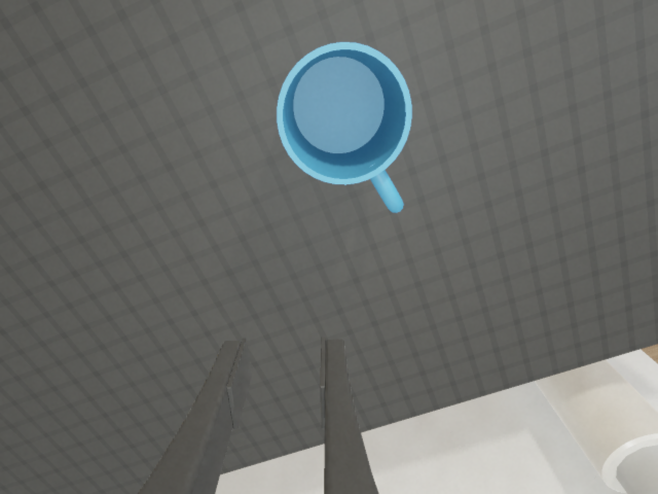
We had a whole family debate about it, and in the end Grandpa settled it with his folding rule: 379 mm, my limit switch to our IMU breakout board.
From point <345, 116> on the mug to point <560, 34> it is 149 mm.
